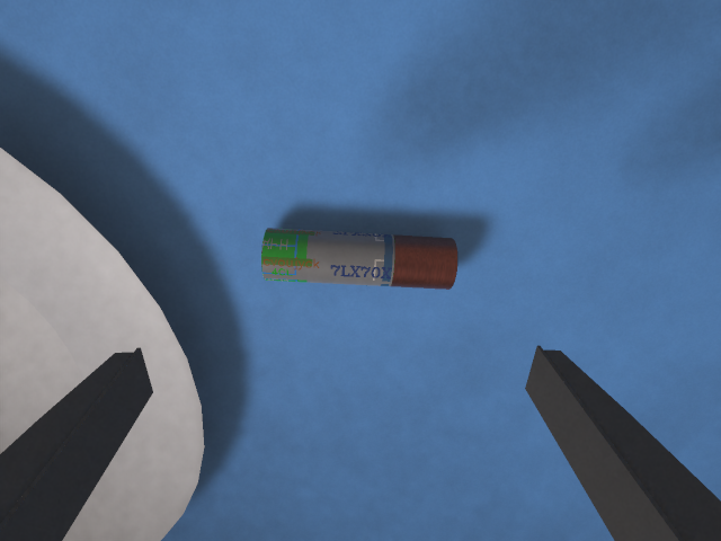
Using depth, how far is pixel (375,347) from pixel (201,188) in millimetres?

91

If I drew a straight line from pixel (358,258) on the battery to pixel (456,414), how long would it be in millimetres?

99

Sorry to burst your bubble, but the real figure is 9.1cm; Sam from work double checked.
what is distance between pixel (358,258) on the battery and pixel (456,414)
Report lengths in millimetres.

91

